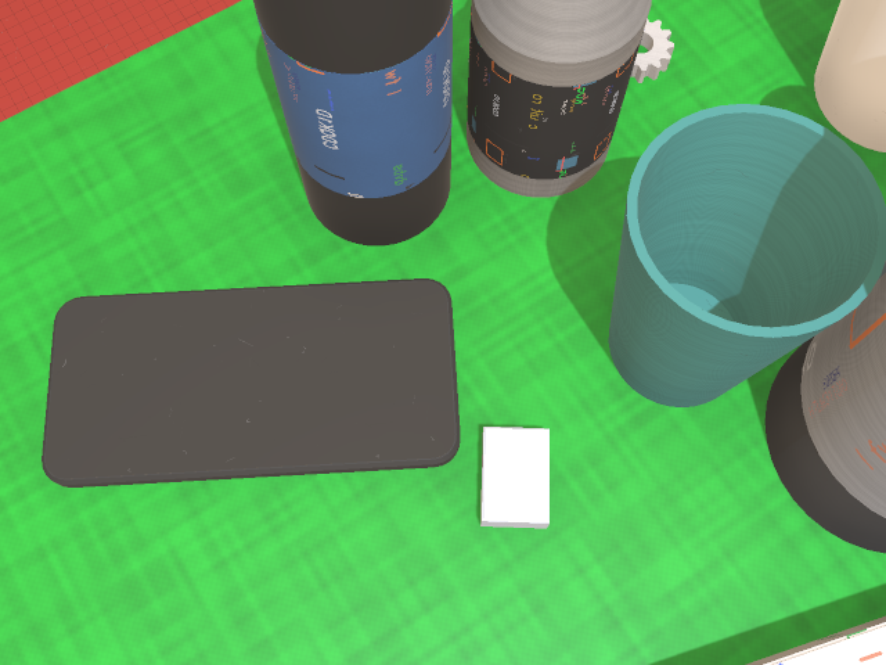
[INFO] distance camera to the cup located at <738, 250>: 0.352 metres.
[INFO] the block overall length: 0.035 metres.
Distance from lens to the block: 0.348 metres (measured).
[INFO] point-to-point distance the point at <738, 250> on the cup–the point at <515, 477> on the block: 0.114 metres.
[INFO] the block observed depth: 0.348 metres.
